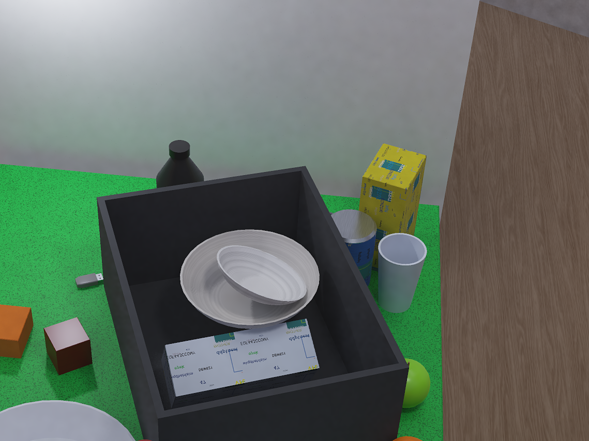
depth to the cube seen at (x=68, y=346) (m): 1.47
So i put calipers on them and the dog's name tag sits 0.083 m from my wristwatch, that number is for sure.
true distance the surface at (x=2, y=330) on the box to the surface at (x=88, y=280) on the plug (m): 0.17
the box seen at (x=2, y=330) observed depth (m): 1.5
